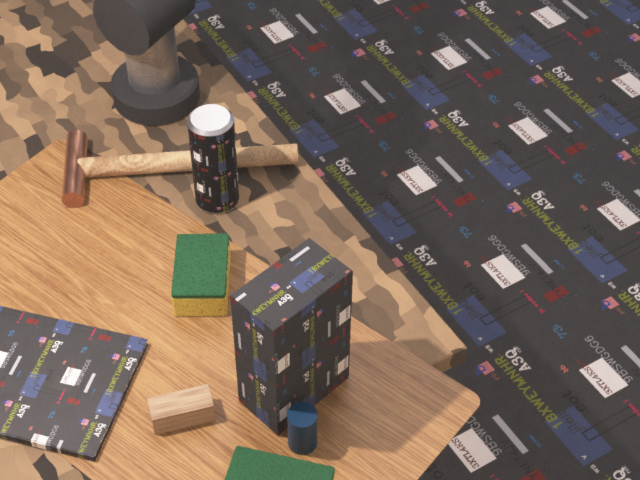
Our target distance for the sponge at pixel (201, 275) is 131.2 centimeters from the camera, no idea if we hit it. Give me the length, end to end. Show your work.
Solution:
Depth ≈ 128.6 cm
Endpoints: (200, 234), (200, 316)
Span in the image = 316 - 234 = 82 px
Focal length ≈ 1160 px
Actual span = depth · span in the image / focal length = 128.6 · 82 / 1160 = 9.1 cm
